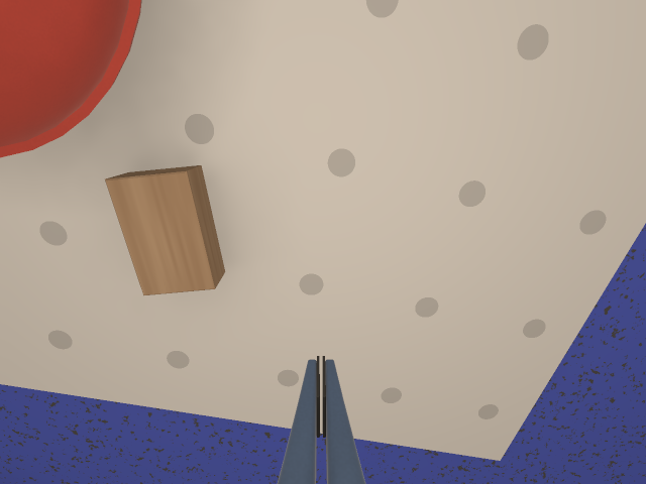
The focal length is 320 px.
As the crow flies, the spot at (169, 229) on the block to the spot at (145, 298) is 5.2 cm.
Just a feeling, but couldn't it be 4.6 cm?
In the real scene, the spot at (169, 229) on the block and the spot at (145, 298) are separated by 5.2 cm, point to point.
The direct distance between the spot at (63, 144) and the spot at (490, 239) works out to 18.8 cm.
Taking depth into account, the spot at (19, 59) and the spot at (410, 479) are 29.3 cm apart.
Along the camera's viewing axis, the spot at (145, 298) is 15.8 cm out.
